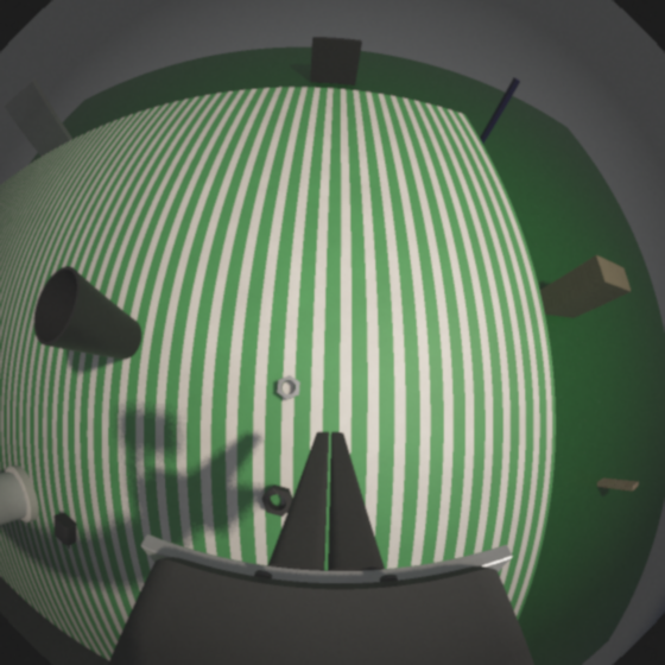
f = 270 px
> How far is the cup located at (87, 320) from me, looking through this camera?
About 5.9 inches.
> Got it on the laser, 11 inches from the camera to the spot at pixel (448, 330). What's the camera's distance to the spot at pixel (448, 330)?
I'll go with the given 11 inches.
